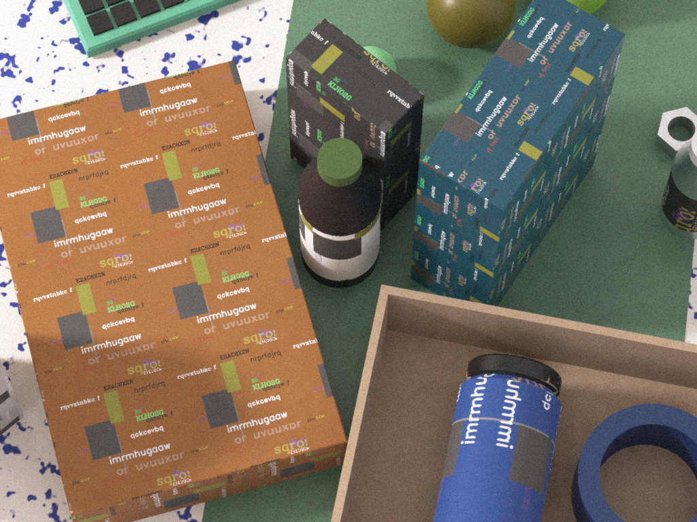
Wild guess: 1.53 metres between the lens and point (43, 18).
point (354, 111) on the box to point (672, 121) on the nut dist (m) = 0.29
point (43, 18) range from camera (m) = 1.79
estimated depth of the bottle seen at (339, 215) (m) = 1.59
